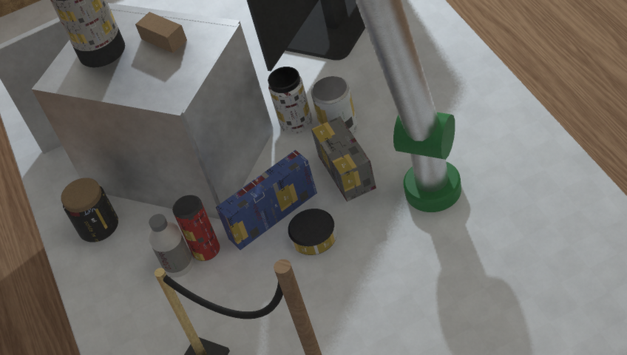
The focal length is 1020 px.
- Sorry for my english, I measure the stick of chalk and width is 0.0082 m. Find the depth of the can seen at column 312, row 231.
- Roughly 1.81 m from the viewpoint.
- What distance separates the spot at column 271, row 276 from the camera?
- Looks like 1.8 m.
